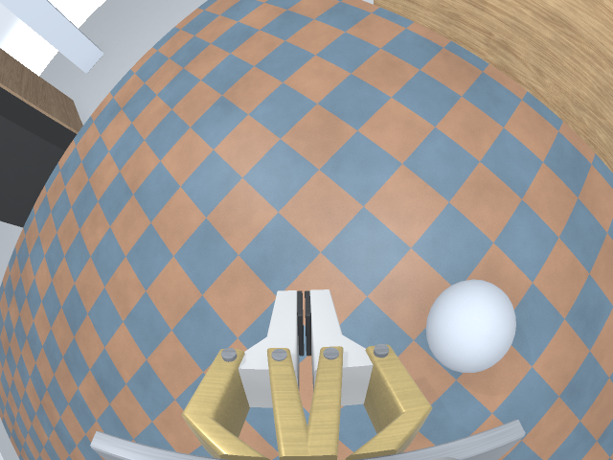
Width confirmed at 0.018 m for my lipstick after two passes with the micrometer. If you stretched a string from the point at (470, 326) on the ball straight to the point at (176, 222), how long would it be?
Around 0.224 m, point to point.
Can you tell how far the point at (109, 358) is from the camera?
Maybe 0.216 m.
